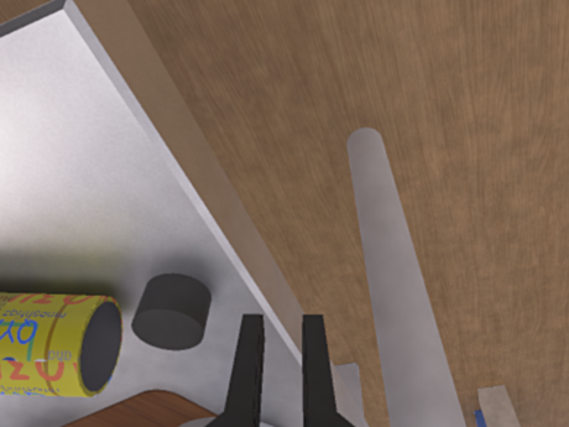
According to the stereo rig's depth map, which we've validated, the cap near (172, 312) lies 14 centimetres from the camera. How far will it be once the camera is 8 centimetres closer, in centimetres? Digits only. 6
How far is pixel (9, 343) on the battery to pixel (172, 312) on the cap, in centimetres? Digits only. 5.4
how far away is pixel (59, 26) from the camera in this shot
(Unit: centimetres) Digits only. 9.7
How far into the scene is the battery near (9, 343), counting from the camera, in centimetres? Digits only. 13.6
